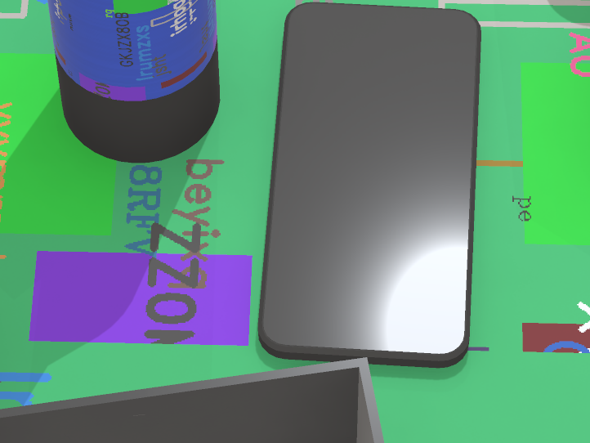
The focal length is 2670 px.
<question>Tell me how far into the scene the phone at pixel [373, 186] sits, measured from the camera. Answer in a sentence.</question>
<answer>The phone at pixel [373, 186] is at a depth of 38.5 inches.</answer>
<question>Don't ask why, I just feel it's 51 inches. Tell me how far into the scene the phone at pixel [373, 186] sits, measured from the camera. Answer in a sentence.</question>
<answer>Relative to the camera, the phone at pixel [373, 186] sits at a depth of 38.5 inches.</answer>
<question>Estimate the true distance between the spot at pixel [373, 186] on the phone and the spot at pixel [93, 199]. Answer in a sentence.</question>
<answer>The Euclidean distance from the spot at pixel [373, 186] on the phone to the spot at pixel [93, 199] measures 4.1 inches.</answer>
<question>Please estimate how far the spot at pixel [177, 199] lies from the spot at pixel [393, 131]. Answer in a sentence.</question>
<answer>Going straight from the spot at pixel [177, 199] to the spot at pixel [393, 131] covers 3.3 inches.</answer>
